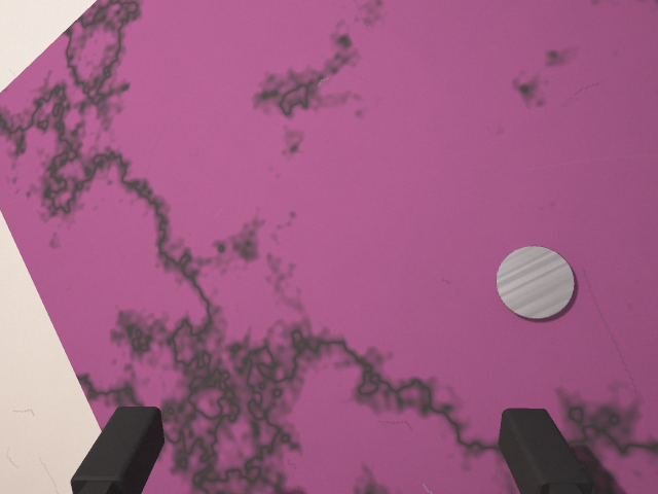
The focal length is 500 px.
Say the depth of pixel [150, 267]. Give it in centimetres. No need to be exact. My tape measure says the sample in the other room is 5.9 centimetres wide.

approximately 17 centimetres

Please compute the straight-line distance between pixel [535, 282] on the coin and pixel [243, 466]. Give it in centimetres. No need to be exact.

approximately 10 centimetres

